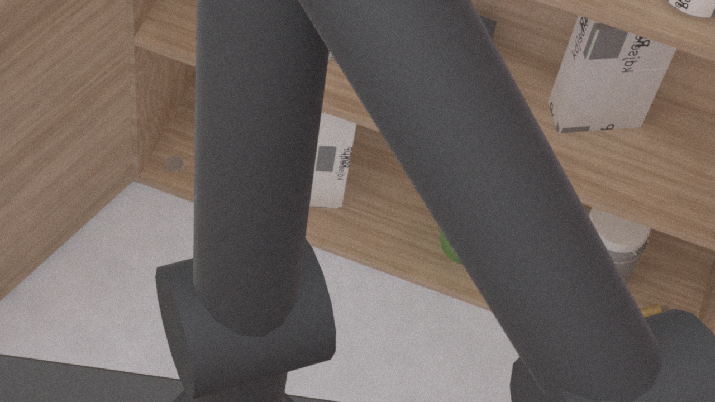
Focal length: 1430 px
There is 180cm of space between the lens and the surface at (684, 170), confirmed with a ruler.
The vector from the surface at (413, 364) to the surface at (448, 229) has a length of 145.7cm.
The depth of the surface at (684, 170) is 180cm.
